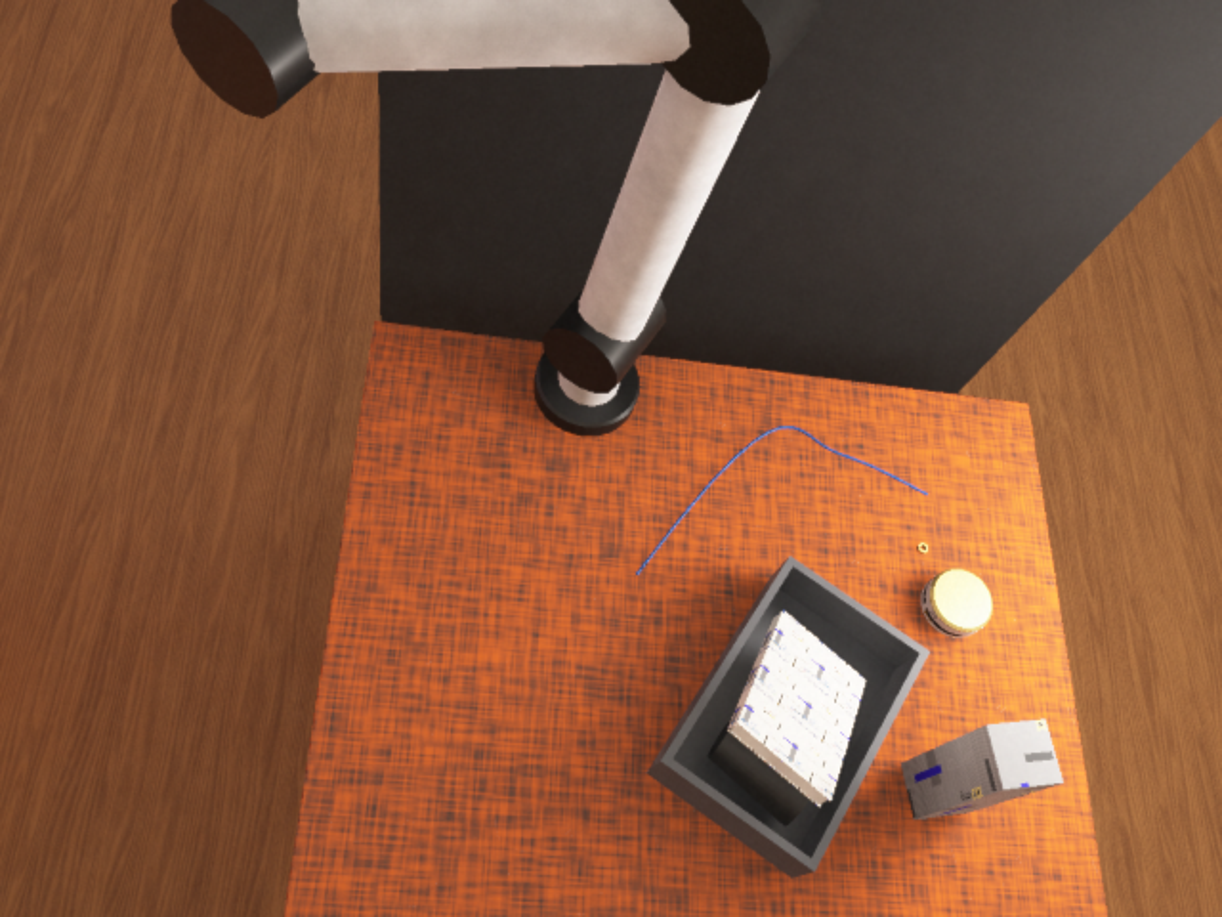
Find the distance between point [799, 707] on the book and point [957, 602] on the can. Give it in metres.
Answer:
0.298 m
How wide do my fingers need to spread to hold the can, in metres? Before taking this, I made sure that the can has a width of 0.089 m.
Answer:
0.089 m
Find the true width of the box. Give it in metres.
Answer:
0.077 m
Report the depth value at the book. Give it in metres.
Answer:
1.226 m
